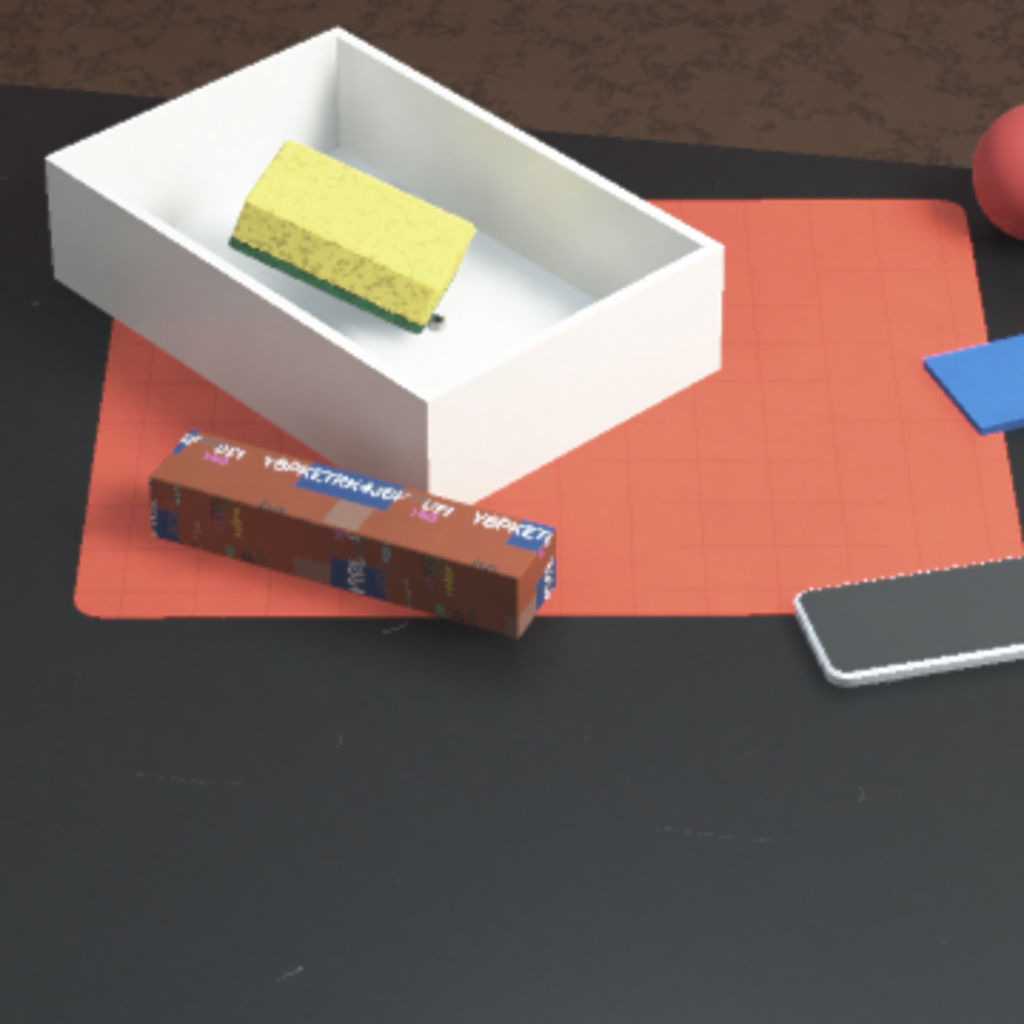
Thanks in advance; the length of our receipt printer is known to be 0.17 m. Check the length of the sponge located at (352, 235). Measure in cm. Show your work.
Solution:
Depth ~ 211.2 cm
Edge pixels: (253, 190), (449, 282)
Size in pixels = sqrt((449 - 253)**2 + (282 - 190)**2) = 217 px
Focal length ~ 4100 px
Real size = depth * size in pixels / focal length = 211.2 * 217 / 4100 = 11.2 cm
